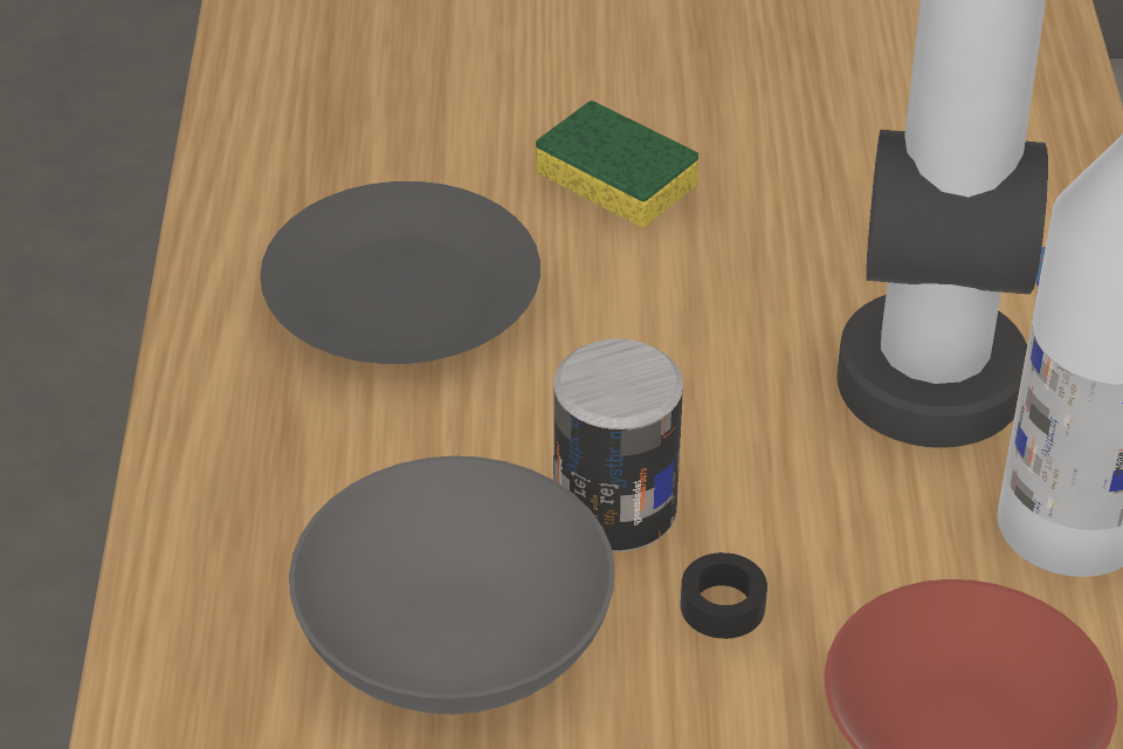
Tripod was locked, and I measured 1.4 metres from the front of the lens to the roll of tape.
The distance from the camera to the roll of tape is 1.4 metres.
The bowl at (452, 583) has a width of 0.18 metres.
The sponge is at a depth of 1.69 metres.
